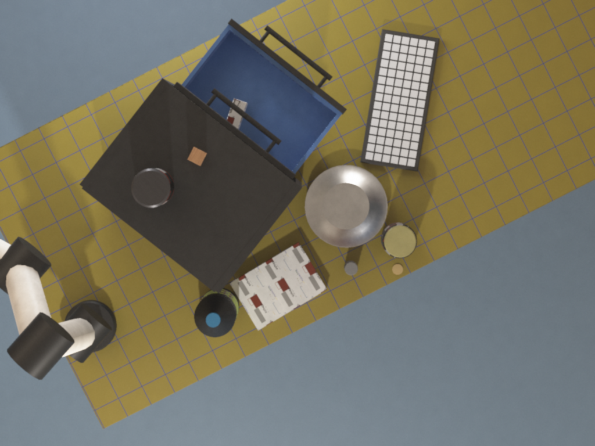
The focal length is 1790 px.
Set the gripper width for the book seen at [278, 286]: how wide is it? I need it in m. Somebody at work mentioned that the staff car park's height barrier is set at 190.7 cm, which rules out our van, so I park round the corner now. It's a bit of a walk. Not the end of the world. 0.12
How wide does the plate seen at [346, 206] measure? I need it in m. 0.18
